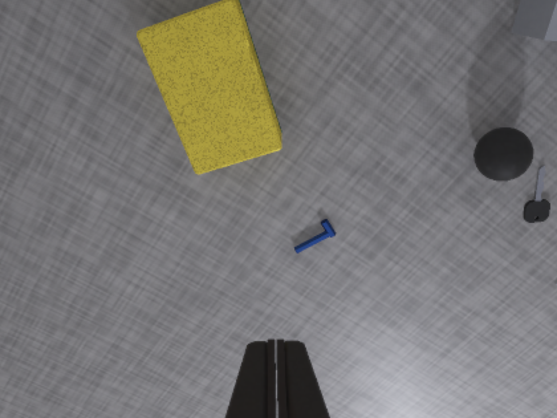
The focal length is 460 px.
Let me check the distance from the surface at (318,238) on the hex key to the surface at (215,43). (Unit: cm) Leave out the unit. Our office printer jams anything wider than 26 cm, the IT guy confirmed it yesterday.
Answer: 19
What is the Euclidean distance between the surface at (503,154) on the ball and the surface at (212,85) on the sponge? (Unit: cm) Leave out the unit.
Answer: 22
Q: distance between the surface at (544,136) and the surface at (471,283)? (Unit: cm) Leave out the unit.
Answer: 15
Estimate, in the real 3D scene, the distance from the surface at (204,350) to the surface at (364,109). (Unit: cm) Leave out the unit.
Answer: 30
